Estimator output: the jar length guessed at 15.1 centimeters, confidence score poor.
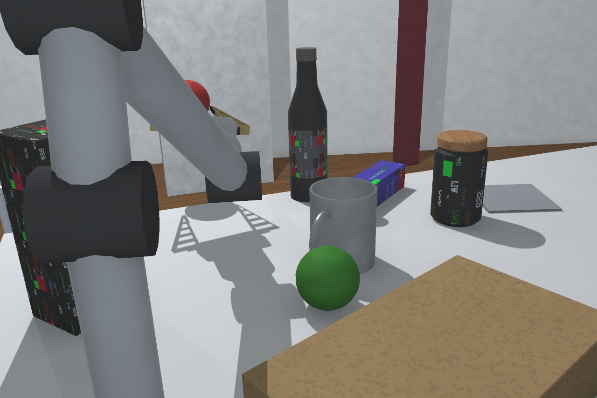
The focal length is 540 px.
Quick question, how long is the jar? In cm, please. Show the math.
Depth ≈ 73.4 cm
Endpoints: (454, 226), (463, 130)
Size in the image = √((463 − 454)² + (226 − 130)²) = 96 px
Real size = depth × size in the image ÷ focal length = 73.4 × 96 ÷ 540 = 13.0 cm
